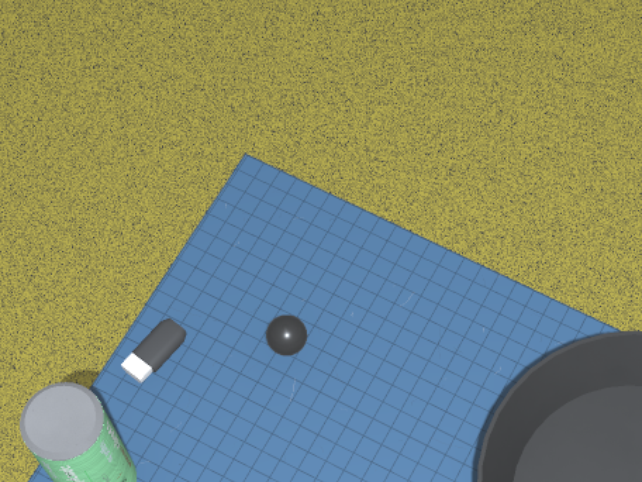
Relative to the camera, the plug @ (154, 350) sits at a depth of 104 cm.
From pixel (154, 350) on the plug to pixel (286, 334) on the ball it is 10 cm.
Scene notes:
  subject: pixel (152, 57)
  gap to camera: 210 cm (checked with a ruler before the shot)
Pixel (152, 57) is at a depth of 210 cm.
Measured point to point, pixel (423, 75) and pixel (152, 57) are 40 cm apart.
